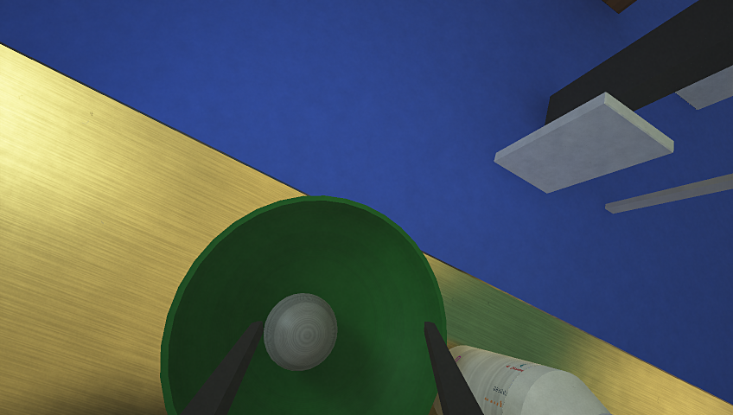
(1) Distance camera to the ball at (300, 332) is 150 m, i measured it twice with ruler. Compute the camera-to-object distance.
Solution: I think there's been a mix-up: it looks like 153 millimetres, not 150 m.
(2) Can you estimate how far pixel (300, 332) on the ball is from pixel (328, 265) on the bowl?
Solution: Approx. 57 millimetres.
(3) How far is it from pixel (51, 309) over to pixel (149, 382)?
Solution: Approx. 61 millimetres.
